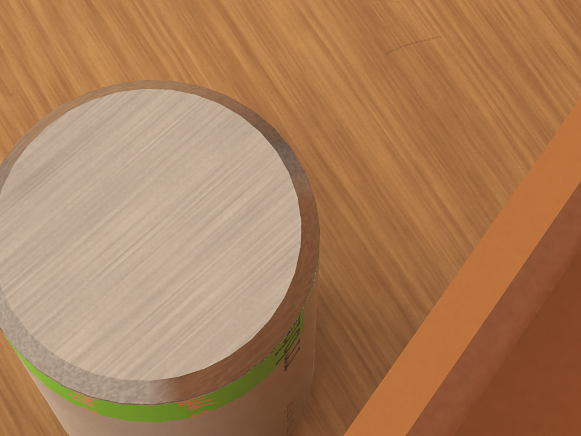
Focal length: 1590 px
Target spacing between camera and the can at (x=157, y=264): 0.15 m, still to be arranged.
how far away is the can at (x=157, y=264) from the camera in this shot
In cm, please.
33.6 centimetres
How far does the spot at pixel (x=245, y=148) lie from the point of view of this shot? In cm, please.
34.5 centimetres
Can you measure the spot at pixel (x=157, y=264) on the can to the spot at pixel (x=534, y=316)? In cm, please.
14.2 centimetres
